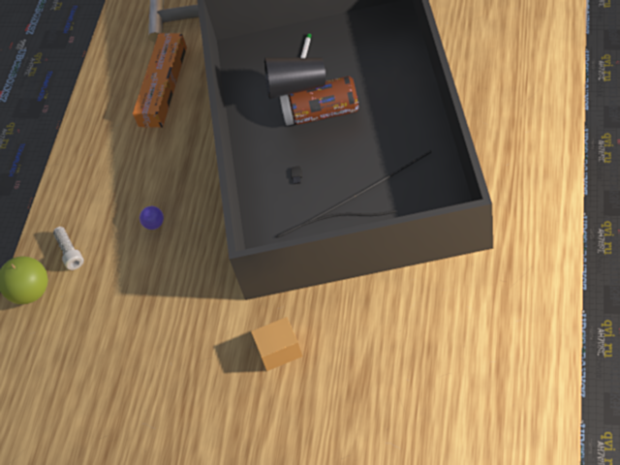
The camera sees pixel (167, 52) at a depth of 6.6 ft.
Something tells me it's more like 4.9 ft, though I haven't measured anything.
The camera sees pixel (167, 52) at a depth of 6.6 ft.
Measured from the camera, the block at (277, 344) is 5.3 ft away.
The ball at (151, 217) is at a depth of 5.9 ft.
